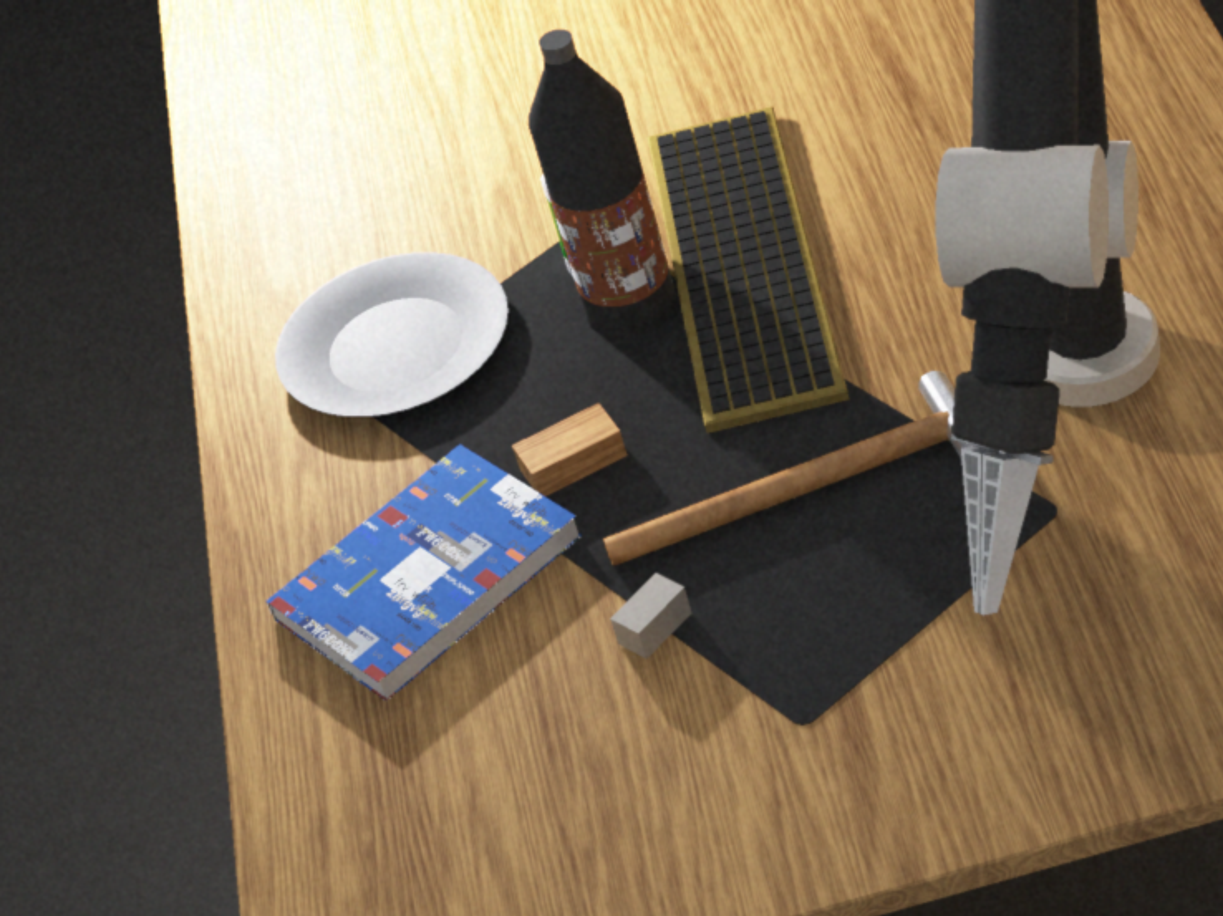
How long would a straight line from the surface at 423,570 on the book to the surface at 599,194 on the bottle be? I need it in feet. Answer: 1.2 feet
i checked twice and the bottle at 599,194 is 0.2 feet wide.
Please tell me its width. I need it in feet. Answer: 0.2 feet
